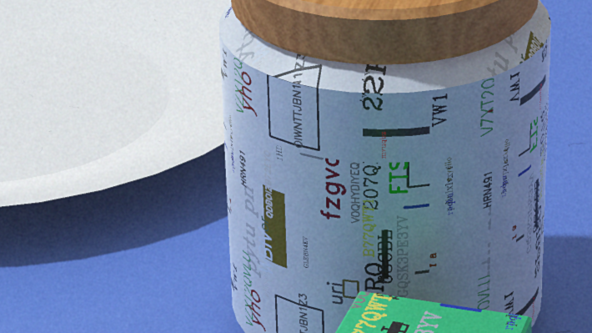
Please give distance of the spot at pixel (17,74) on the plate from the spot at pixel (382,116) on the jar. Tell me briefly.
About 25 centimeters, straight-line.
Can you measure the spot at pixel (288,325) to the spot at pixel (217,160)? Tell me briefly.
That's roughly 13 centimeters.
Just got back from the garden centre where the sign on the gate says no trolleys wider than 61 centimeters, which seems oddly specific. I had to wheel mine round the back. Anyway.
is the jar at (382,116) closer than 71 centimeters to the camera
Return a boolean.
true
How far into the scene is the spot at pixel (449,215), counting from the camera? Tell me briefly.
I'd say 51 centimeters.
